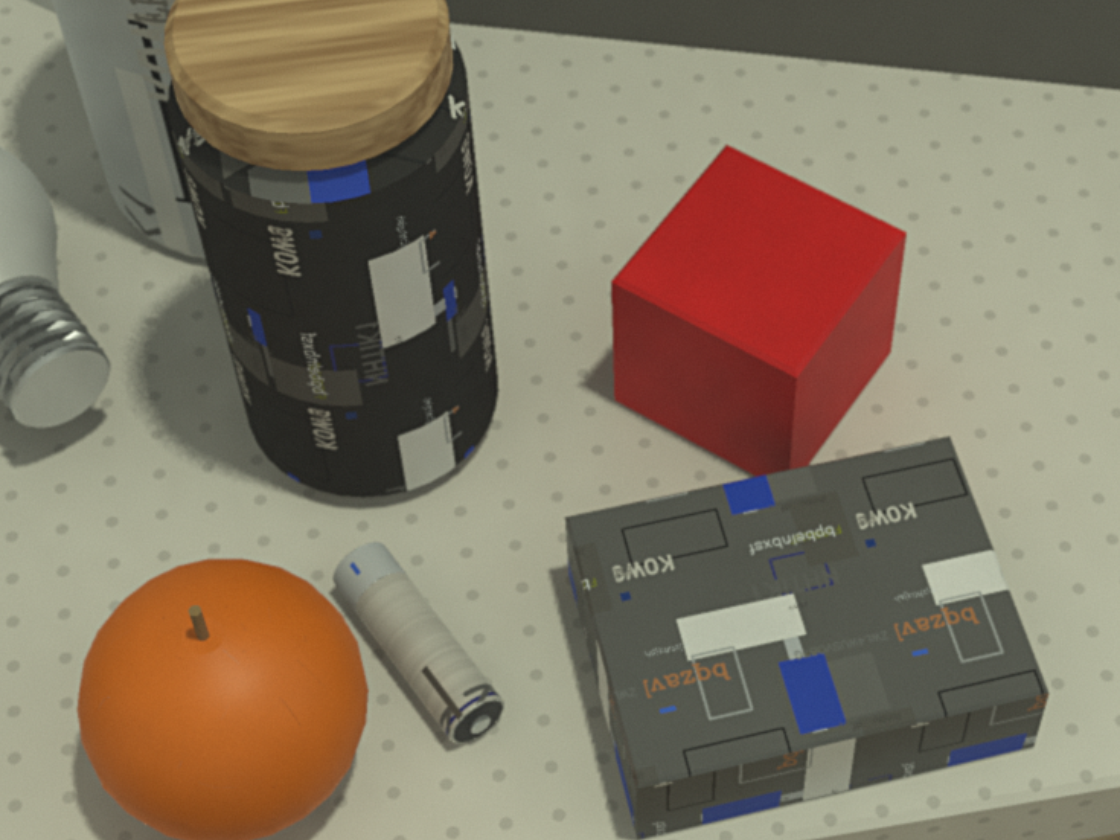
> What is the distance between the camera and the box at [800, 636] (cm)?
The camera is 49.6 cm from the box at [800, 636].
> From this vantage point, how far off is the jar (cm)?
About 45.5 cm from the camera.
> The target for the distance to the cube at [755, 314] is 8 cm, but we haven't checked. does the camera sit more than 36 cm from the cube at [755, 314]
yes
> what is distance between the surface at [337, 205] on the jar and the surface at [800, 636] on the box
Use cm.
Close to 13.6 cm.
